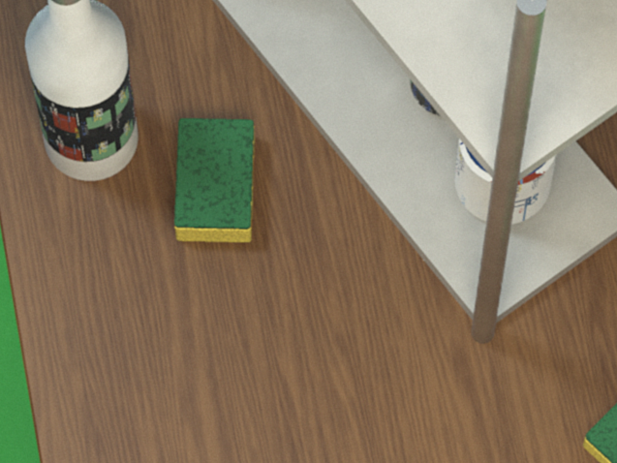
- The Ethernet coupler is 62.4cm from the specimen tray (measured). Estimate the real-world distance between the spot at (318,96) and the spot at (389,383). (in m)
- about 0.25 m
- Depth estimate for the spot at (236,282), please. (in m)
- about 2.6 m
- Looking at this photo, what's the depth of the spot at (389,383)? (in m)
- about 2.56 m
